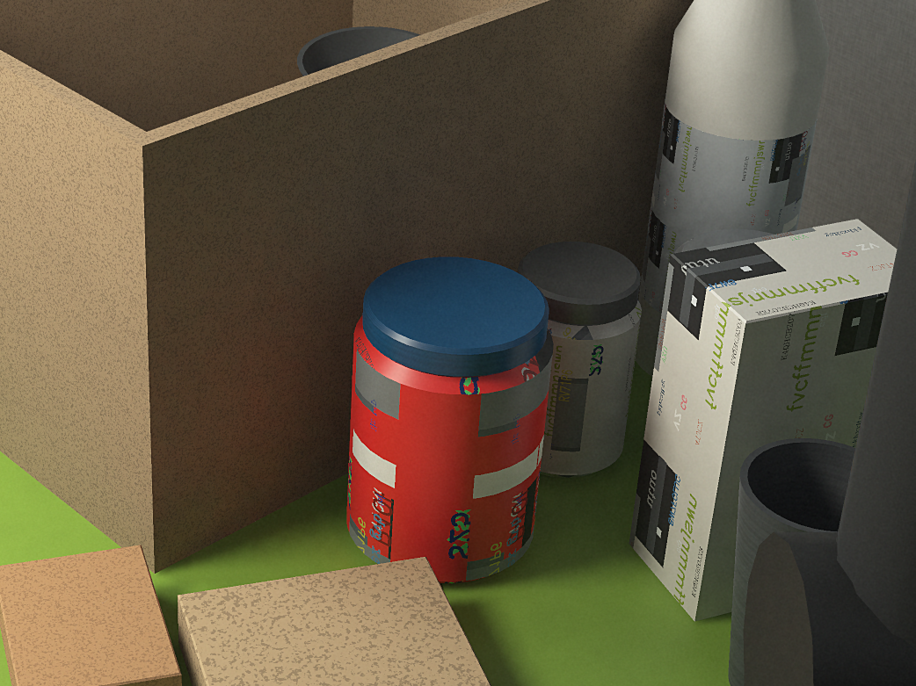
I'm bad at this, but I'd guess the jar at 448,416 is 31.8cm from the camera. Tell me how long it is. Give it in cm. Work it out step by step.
Distance from the camera ≈ 86.5 cm
Edges: (429, 563), (462, 257)
Apparent size = √((462 - 429)² + (563 - 257)²) = 308 px
Focal length ≈ 1900 px
True size = distance from the camera × apparent size / focal length = 86.5 × 308 / 1900 = 14.0 cm
